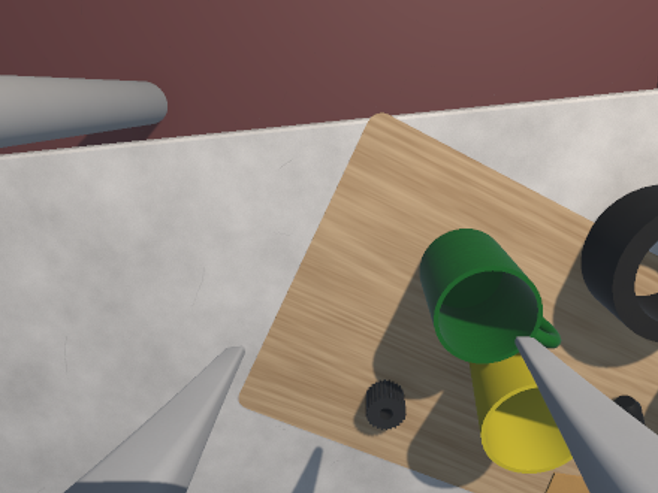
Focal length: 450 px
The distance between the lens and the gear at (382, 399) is 36 cm.
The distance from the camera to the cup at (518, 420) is 33 cm.
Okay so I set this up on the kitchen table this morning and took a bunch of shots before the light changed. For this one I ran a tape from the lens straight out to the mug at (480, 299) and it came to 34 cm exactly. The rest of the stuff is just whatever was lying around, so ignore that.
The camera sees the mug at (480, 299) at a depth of 34 cm.
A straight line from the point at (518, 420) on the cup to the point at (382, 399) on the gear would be 11 cm long.
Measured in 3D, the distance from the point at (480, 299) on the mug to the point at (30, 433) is 40 cm.
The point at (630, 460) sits 9 cm from the camera.
